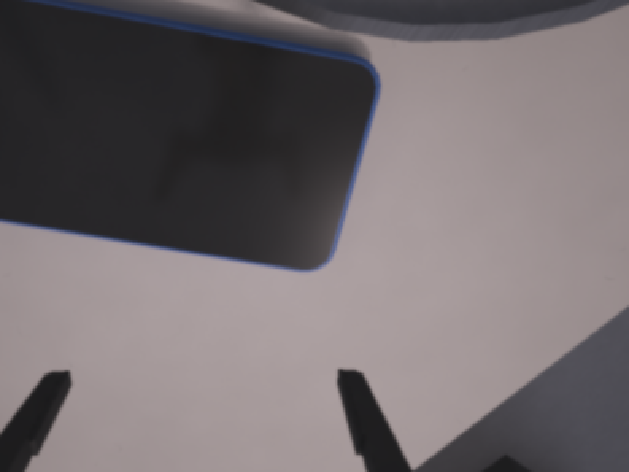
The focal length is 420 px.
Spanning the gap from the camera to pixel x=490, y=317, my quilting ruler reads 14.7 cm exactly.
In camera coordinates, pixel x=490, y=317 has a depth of 14.7 cm.
